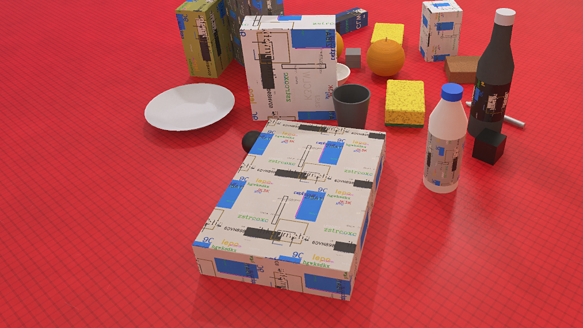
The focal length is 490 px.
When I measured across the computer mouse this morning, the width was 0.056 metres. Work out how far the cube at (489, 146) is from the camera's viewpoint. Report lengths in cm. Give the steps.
Actual span ~ 5.0 cm
Opposite edges: (474, 141), (503, 151)
Span in the image = sqrt((503 - 474)**2 + (151 - 141)**2) = 31 px
Depth = focal length * actual span / span in the image = 490 * 5.0 / 31 = 79.0 cm
